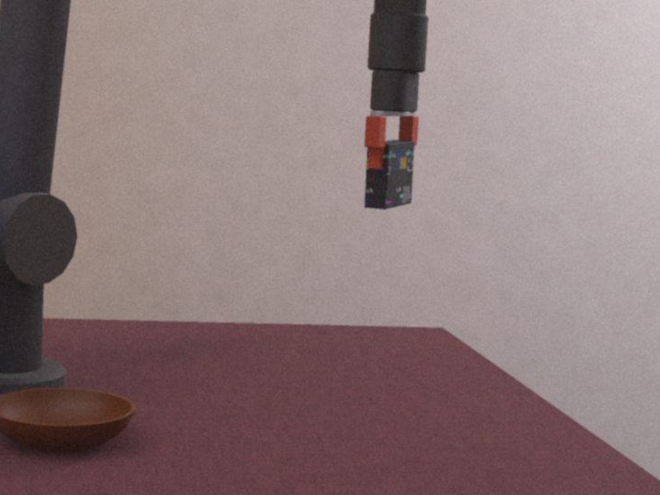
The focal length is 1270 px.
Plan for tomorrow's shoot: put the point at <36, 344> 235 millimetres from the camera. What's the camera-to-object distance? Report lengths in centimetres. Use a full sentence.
The z-distance from the camera to the point at <36, 344> is 108.8cm.

